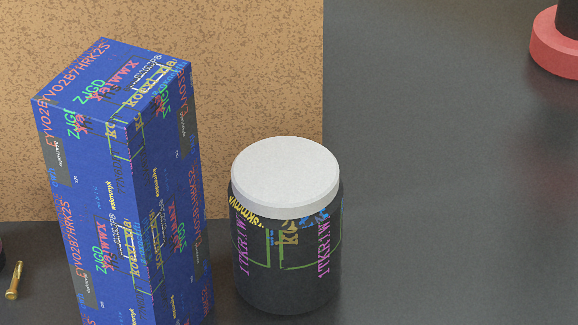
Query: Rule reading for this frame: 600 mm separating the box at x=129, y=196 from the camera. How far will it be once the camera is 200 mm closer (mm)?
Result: 400 mm
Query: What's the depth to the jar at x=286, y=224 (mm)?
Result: 685 mm
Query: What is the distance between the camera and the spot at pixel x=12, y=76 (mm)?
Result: 735 mm
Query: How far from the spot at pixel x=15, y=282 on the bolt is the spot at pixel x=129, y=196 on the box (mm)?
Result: 219 mm
